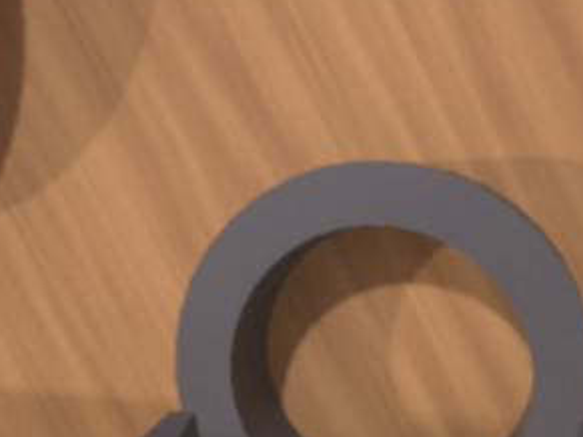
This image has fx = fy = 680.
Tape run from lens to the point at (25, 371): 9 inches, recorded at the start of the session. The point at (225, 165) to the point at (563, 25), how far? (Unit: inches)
It comes to 3.8 inches.
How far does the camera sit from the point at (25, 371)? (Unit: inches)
9 inches from the camera.
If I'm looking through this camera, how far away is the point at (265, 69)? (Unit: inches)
The depth is 7.7 inches.
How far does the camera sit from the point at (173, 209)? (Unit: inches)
The camera is 8.2 inches from the point at (173, 209).
